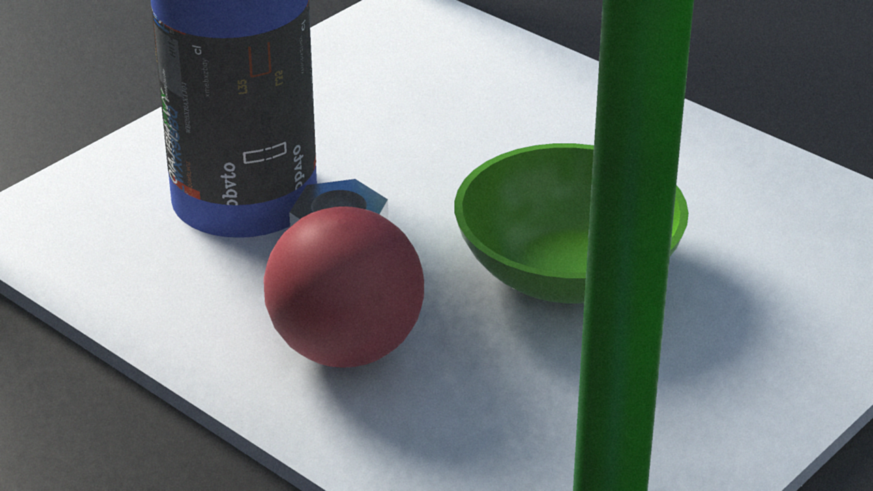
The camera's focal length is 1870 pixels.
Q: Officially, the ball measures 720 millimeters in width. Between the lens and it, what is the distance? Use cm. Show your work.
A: 720 millimeters can't be right, so I'll go by the picture.
Real span ~ 5.3 cm
Edge pixels: (264, 287), (423, 287)
Span in pixels = 423 - 264 = 159 px
Depth = focal length * real span / span in pixels = 1870 * 5.3 / 159 = 62.3 cm
